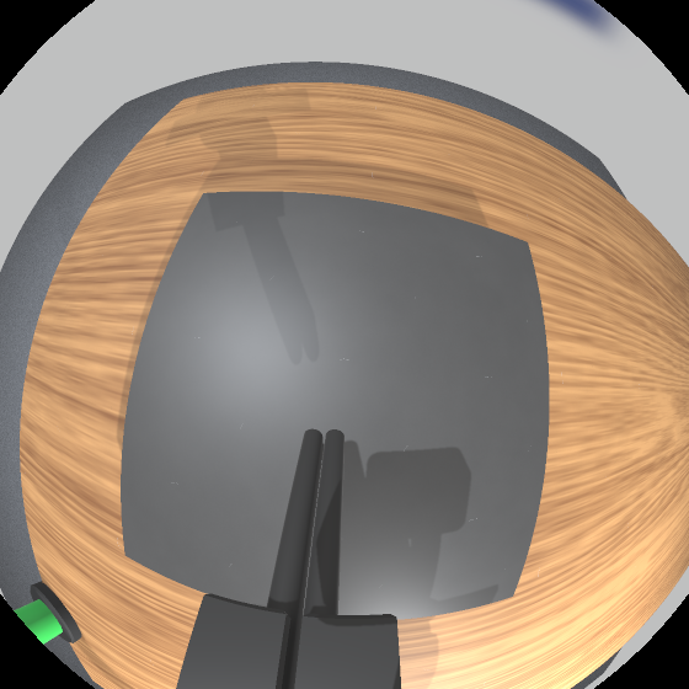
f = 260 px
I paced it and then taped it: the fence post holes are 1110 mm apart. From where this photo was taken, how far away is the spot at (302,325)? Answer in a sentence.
Relative to the camera, the spot at (302,325) sits at a depth of 124 mm.
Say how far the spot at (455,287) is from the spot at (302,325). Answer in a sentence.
A string stretched from the spot at (455,287) to the spot at (302,325) would measure 86 mm.
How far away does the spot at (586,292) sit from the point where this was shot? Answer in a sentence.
In camera coordinates, the spot at (586,292) has a depth of 193 mm.
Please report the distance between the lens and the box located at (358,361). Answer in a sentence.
The distance between the lens and the box located at (358,361) is 121 mm.
